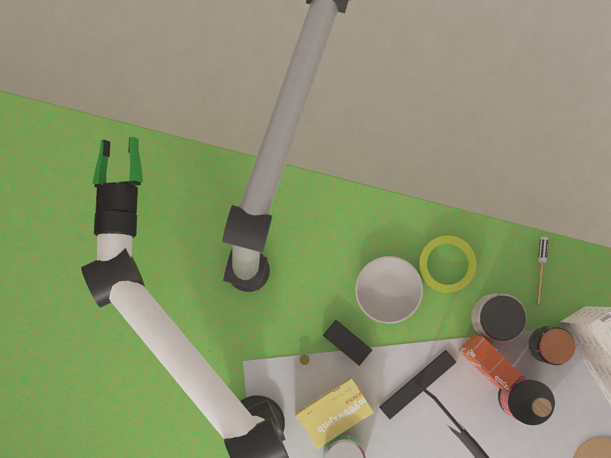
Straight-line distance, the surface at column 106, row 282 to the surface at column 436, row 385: 2.1 ft.
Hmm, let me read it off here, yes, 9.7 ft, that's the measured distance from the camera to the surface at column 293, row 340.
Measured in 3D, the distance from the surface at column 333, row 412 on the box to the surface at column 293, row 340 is 0.5 ft.
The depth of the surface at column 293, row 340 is 9.7 ft.
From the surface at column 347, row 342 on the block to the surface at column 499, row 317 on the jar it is 0.9 ft.
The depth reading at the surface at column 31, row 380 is 9.7 ft.
